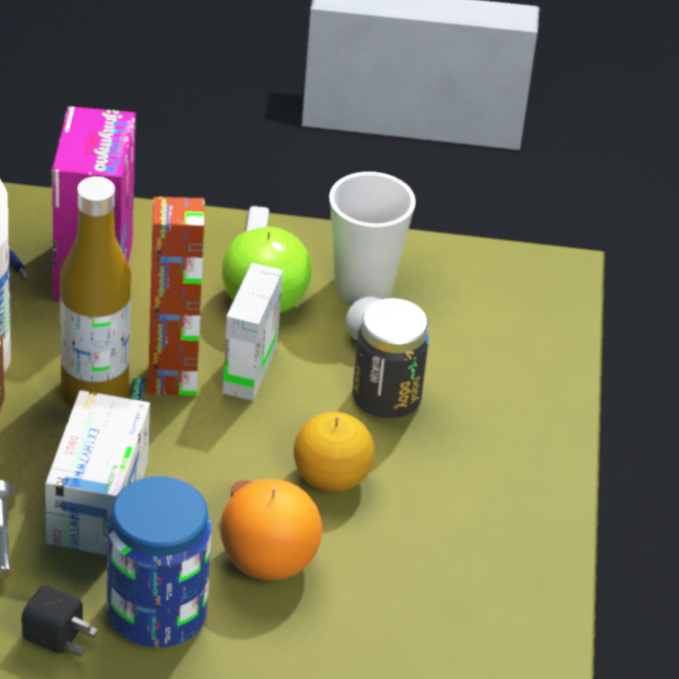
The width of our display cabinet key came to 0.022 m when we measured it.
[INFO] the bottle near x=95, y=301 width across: 0.06 m.
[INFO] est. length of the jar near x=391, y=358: 0.1 m.
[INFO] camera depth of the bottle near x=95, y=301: 2.07 m.
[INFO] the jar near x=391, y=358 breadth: 0.06 m.
